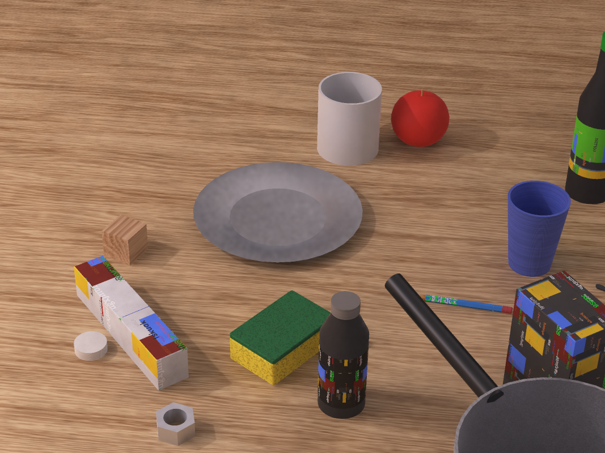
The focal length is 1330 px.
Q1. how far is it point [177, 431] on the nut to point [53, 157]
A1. 0.57 m

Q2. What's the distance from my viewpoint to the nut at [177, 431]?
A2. 1.37 m

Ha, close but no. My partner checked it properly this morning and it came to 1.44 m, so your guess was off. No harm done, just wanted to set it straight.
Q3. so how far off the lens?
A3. 1.44 m

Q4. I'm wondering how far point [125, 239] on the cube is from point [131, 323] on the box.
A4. 0.17 m

